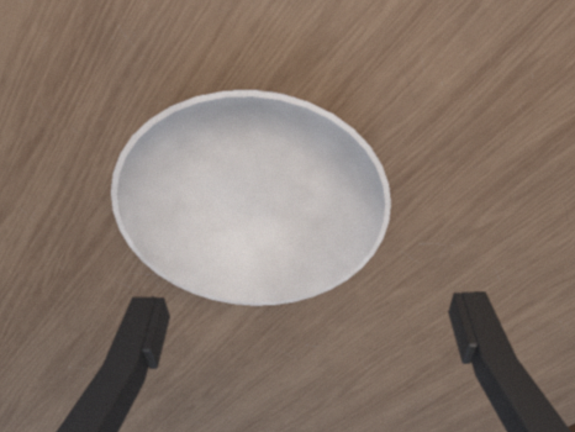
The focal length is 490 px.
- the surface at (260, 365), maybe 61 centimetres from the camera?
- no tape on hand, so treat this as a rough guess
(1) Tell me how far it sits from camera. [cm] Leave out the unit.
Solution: 44.8
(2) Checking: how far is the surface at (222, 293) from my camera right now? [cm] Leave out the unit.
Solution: 32.3
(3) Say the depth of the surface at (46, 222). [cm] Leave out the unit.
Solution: 33.7
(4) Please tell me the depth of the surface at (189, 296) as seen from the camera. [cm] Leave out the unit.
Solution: 38.6
